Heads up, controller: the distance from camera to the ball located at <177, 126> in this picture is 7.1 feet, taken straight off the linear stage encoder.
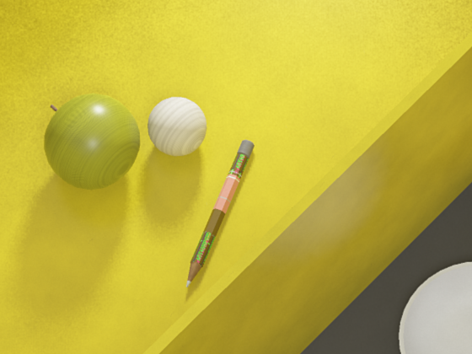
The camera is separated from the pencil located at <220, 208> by 7.1 feet.
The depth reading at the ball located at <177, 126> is 7.1 feet.
